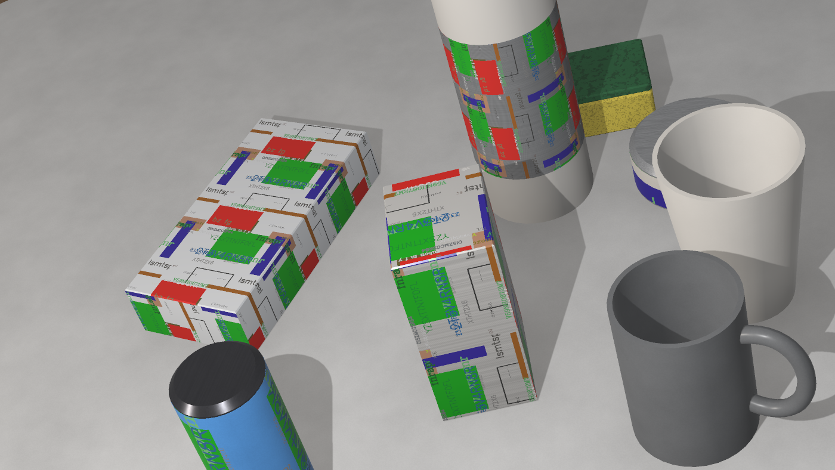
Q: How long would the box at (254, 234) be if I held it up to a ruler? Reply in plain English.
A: About 191 mm, I think.
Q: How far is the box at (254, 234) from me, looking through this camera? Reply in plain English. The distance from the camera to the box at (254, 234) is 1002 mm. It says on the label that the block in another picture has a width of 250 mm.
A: 1002 mm.
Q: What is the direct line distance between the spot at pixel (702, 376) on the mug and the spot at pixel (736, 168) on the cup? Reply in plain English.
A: Straight line: 170 mm.
